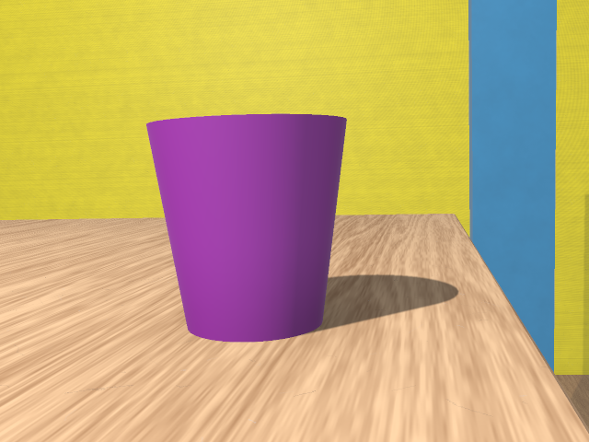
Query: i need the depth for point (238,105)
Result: About 2774 mm
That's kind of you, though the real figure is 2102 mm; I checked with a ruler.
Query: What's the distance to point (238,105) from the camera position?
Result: 2102 mm
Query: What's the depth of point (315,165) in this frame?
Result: About 178 mm
